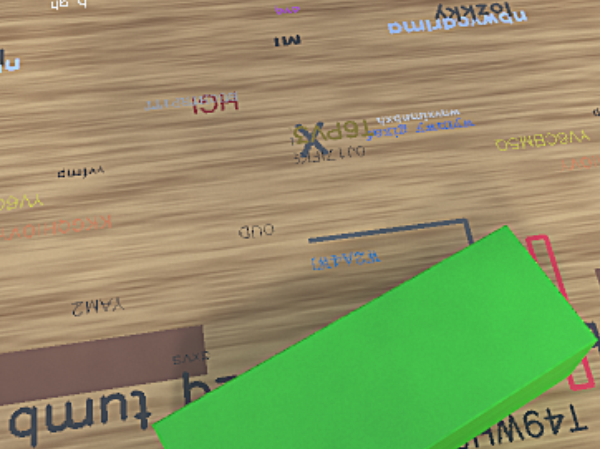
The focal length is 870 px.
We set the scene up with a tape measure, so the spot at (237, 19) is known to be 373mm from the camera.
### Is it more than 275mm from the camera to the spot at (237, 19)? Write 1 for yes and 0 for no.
1

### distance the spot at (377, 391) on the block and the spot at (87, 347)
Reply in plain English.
It comes to 105mm.

